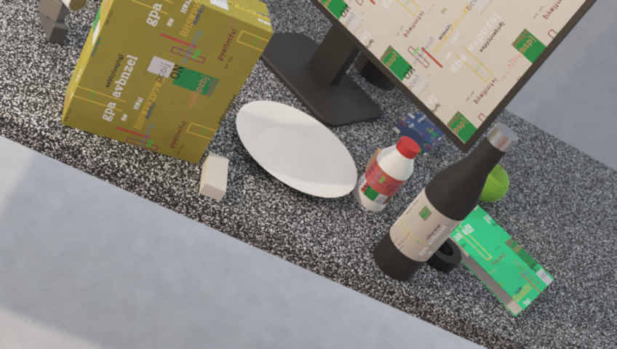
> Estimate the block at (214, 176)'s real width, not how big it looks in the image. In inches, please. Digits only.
1.2
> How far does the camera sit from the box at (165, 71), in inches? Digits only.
30
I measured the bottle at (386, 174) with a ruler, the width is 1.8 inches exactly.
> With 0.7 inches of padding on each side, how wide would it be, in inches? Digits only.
3.2
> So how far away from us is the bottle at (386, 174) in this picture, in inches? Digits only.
35.3
